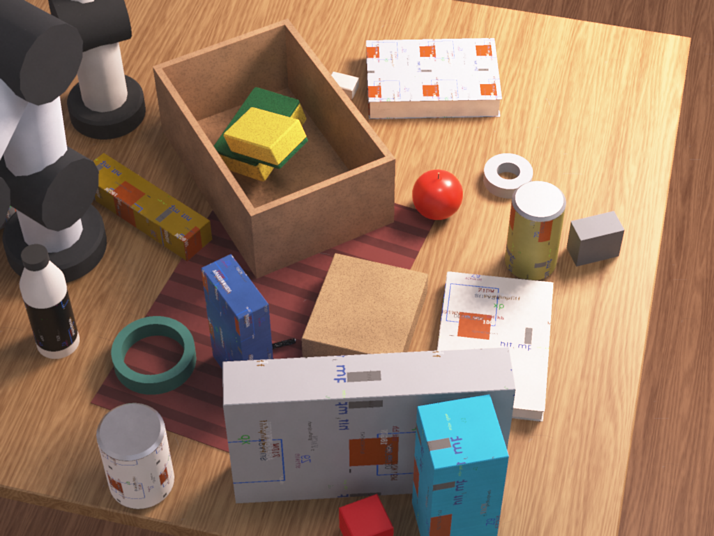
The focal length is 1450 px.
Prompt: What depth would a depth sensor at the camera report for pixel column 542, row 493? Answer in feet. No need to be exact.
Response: 5

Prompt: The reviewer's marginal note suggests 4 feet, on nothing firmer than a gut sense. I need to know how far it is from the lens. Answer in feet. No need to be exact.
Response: 5

